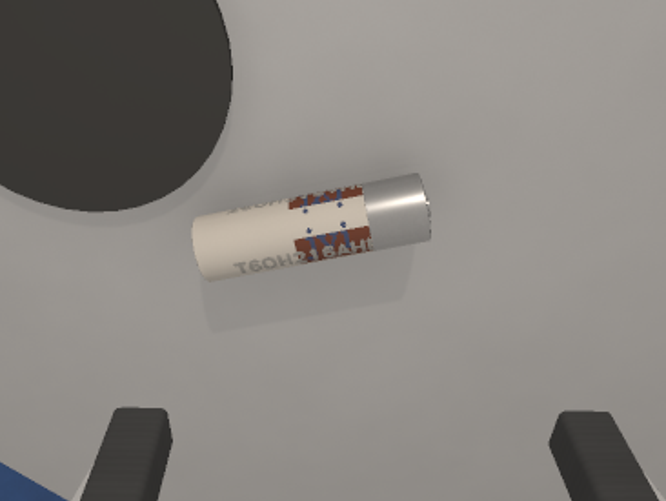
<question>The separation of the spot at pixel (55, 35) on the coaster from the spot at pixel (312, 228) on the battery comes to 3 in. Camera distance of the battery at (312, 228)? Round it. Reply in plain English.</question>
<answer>The camera sees the battery at (312, 228) at a depth of 6 in.</answer>
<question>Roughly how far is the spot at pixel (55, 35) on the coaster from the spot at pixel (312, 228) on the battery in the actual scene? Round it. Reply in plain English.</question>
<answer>The spot at pixel (55, 35) on the coaster and the spot at pixel (312, 228) on the battery are 3 in apart.</answer>
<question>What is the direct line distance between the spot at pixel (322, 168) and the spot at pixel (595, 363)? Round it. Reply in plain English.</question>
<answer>The direct distance between the spot at pixel (322, 168) and the spot at pixel (595, 363) works out to 5 in.</answer>
